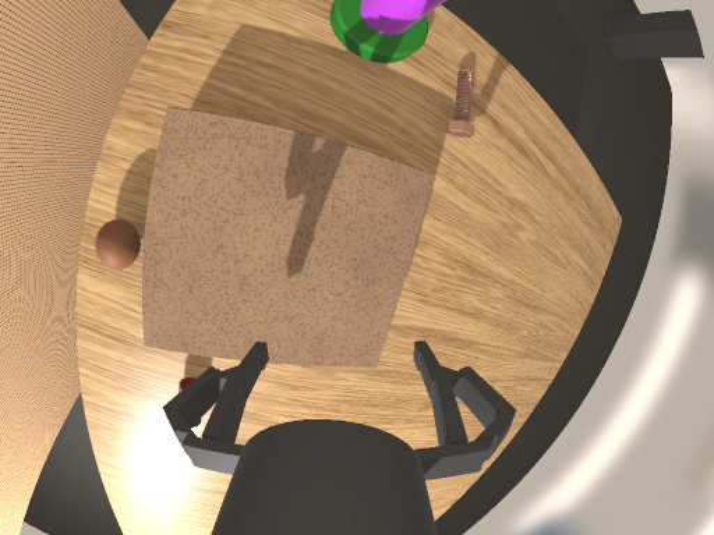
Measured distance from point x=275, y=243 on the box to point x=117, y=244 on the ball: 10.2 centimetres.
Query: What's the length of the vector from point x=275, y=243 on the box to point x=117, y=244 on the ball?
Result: No need to estimate: it's 10.2 centimetres.
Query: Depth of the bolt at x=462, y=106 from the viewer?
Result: The depth is 19.9 centimetres.
